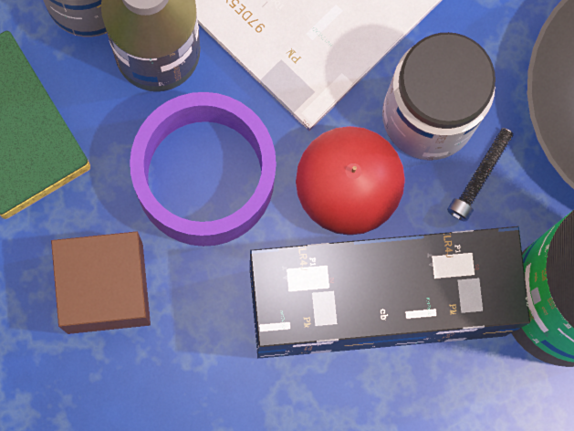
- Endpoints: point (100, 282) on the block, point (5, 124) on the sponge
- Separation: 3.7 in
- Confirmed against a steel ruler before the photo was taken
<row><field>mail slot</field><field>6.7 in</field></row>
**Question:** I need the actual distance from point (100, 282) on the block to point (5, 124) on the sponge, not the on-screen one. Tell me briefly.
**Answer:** Using the given value, 3.7 in.

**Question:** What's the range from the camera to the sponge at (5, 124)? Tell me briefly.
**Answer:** The depth is 29.3 in.

